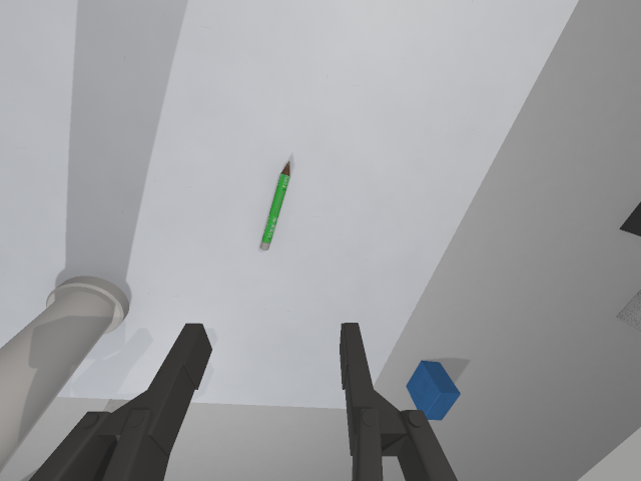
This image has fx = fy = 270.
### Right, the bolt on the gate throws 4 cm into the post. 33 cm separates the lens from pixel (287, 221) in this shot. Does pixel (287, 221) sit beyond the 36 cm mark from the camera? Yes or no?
No.

